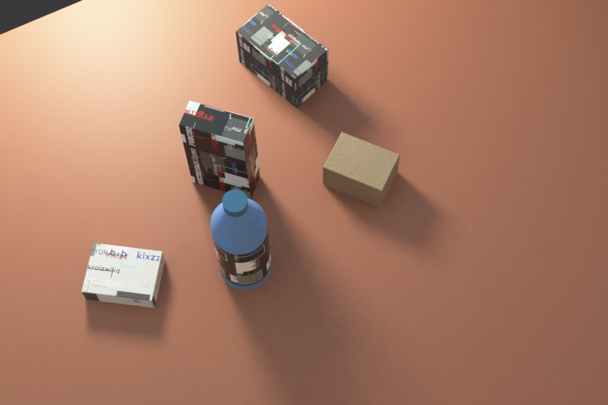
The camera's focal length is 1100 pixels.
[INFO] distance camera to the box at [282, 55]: 5 feet.
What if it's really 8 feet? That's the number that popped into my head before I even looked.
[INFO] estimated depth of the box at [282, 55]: 5 feet.
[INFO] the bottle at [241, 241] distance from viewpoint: 4 feet.
